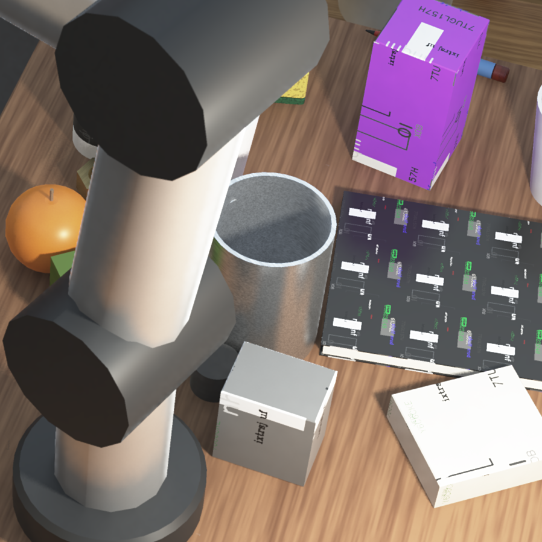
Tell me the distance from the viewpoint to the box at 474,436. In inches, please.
~53.2 inches.
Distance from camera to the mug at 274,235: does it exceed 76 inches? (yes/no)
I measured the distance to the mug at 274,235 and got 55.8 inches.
No.
